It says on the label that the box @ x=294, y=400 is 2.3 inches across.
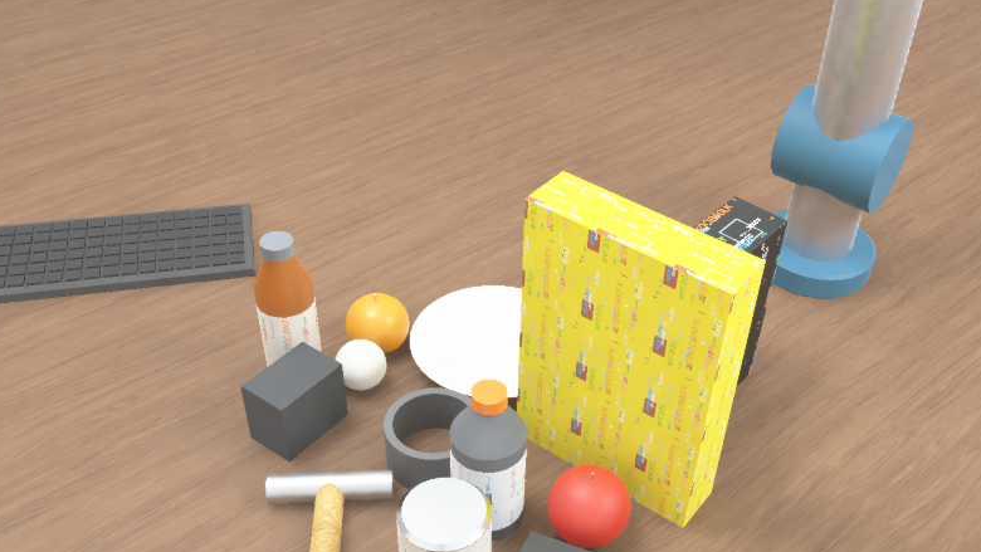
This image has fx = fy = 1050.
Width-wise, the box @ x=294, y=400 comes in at 2.3 inches.
